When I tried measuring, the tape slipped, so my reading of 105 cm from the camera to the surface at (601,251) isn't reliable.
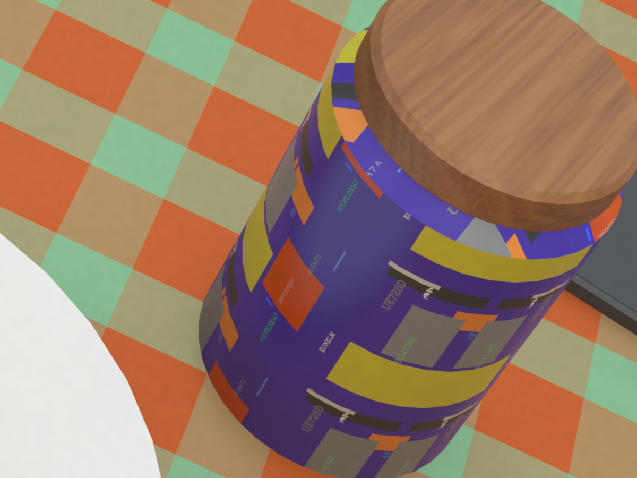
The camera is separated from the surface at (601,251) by 70 cm.
